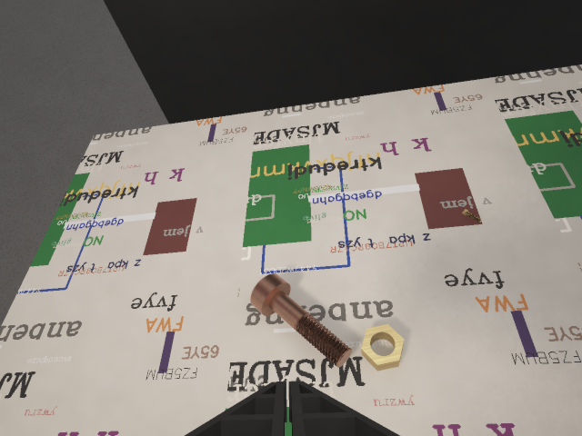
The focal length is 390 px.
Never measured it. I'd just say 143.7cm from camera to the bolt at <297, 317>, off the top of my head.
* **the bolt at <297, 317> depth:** 27.9cm
